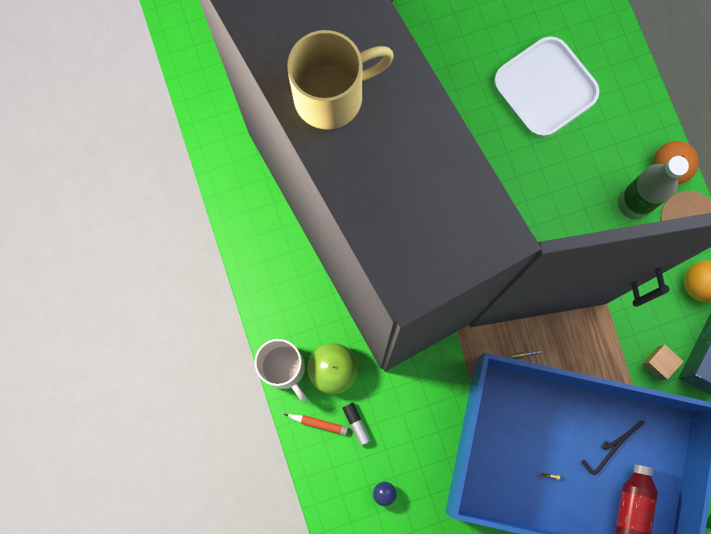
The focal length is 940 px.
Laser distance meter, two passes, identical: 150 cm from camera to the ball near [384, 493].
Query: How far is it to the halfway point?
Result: That would be 75 cm.
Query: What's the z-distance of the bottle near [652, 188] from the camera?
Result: Depth: 147 cm.
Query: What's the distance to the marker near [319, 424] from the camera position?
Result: It's 154.4 cm away.
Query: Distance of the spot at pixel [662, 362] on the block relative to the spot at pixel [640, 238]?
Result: I get 64.3 cm.
